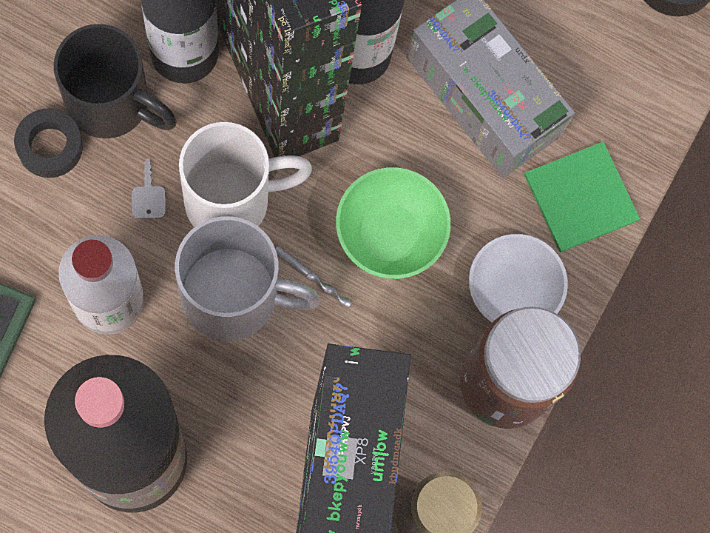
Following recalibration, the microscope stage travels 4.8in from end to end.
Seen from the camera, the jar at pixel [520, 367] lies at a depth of 48in.
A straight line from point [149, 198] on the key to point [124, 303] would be 5in long.
